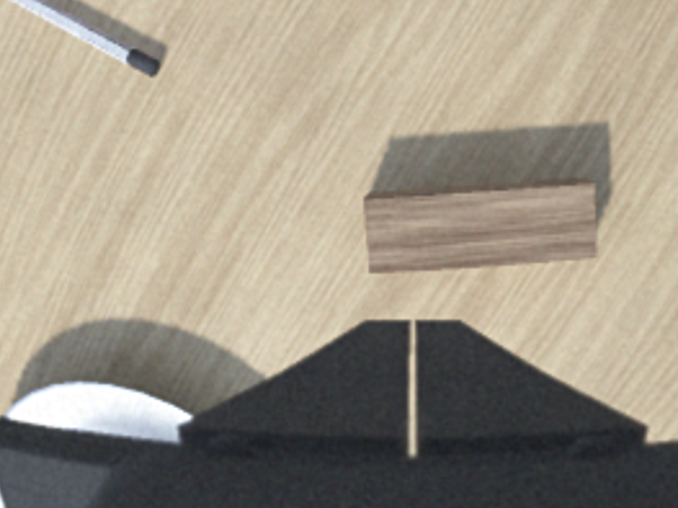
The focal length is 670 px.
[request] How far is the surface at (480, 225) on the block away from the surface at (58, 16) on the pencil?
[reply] 185 millimeters
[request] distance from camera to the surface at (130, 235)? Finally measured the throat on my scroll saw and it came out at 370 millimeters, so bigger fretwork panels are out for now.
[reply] 267 millimeters
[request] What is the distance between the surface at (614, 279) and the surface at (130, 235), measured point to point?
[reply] 190 millimeters
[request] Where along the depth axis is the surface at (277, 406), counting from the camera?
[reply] 76 millimeters
